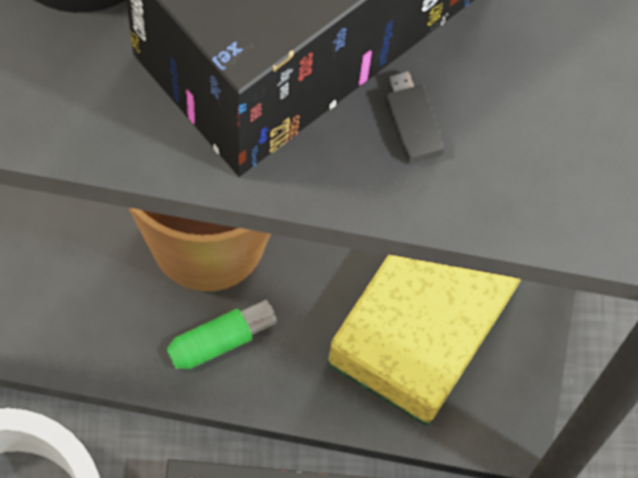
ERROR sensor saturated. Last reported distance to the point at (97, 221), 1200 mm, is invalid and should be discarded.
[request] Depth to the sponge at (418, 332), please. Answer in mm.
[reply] 932 mm
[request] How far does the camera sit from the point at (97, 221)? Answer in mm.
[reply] 984 mm
